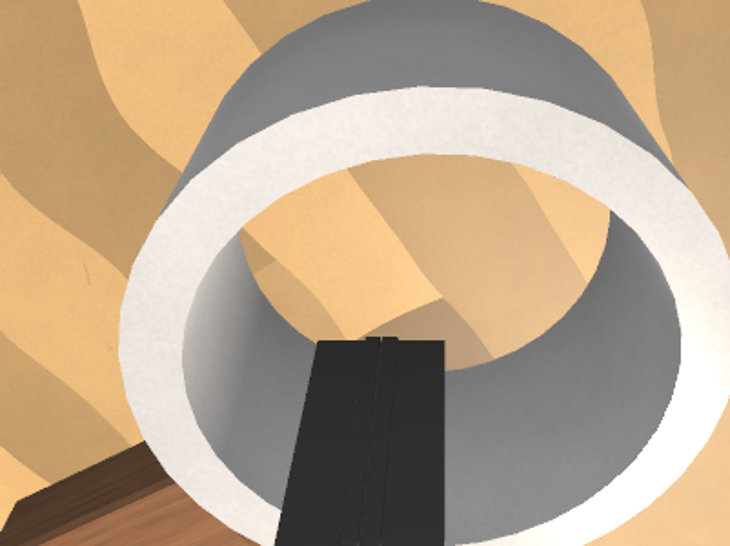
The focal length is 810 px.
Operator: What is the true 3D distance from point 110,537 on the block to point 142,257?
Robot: About 99 millimetres.
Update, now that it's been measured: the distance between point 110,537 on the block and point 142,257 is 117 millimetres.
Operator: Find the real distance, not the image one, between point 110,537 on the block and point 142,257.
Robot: Based on your figure, 117 millimetres.
